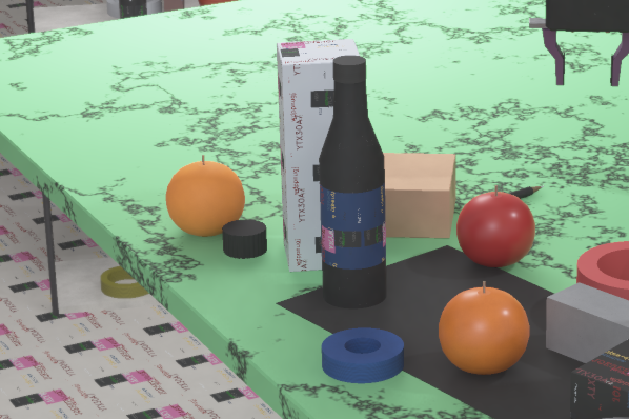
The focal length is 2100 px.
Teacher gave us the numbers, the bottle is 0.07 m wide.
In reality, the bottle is 0.07 m wide.
